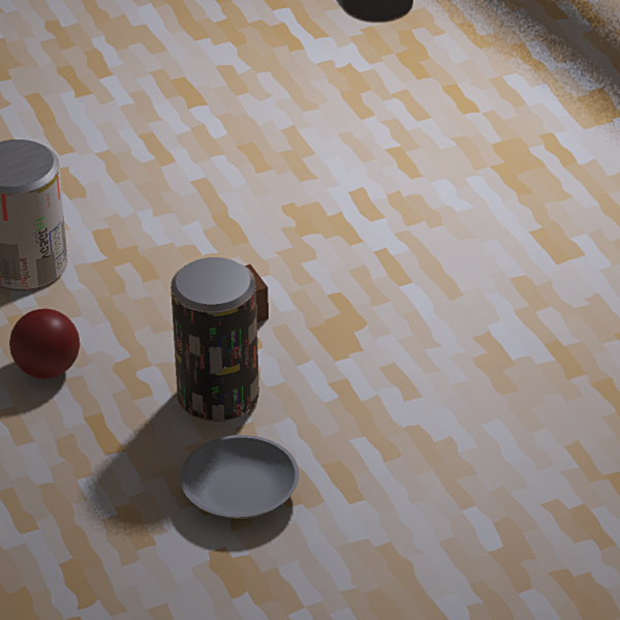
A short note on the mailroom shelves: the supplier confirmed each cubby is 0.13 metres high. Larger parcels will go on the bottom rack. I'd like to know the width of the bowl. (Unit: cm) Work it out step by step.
Distance ≈ 198.2 cm
Edges: (180, 476), (298, 476)
Size in the image = 298 − 180 = 118 px
Focal length ≈ 2570 px
Real size = distance × size in the image ÷ focal length = 198.2 × 118 ÷ 2570 = 9.1 cm
